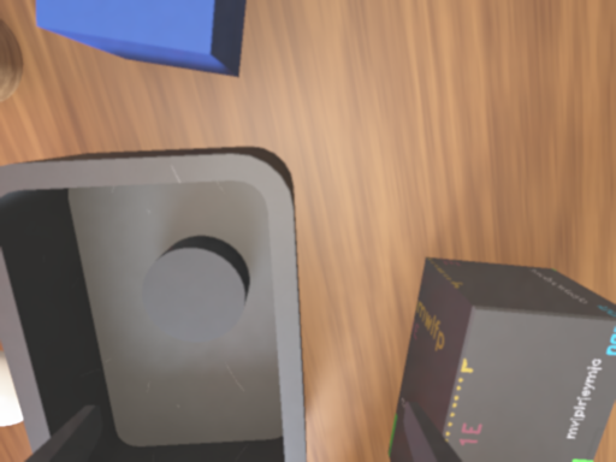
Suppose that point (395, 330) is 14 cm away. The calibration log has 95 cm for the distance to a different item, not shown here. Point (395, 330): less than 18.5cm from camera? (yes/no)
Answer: Yes.
